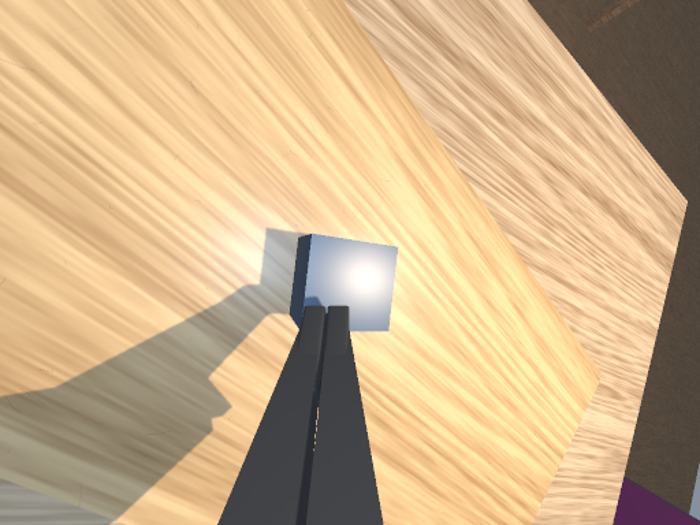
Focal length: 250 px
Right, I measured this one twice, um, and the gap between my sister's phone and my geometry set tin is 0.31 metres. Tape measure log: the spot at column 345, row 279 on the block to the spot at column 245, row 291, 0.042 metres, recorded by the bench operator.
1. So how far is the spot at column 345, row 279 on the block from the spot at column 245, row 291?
0.042 metres
